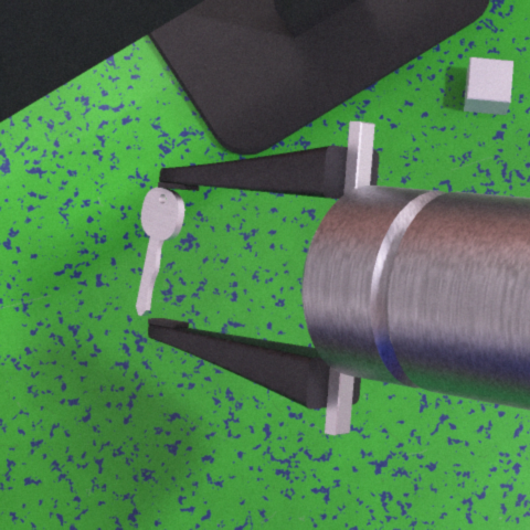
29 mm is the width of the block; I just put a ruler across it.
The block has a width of 29 mm.
